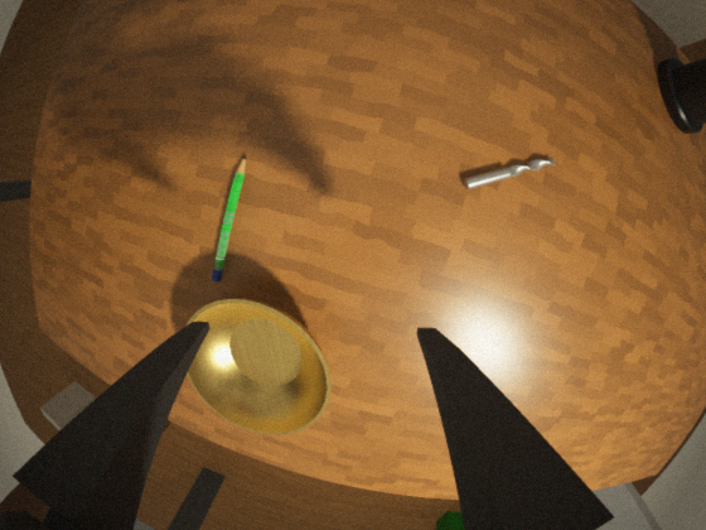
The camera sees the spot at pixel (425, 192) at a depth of 197 millimeters.
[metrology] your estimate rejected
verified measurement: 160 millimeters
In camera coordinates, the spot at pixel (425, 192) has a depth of 160 millimeters.
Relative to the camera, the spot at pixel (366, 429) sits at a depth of 201 millimeters.
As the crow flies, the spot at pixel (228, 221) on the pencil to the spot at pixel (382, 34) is 150 millimeters.
